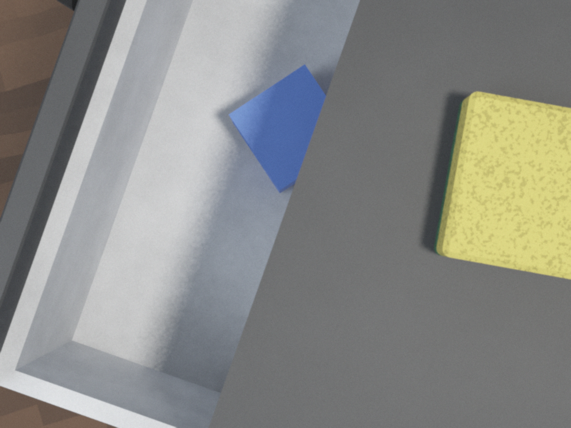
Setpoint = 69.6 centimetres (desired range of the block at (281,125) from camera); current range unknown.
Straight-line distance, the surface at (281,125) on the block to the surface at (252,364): 15.7 centimetres.
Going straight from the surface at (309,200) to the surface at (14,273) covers 12 centimetres.
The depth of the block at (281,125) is 52.9 centimetres.
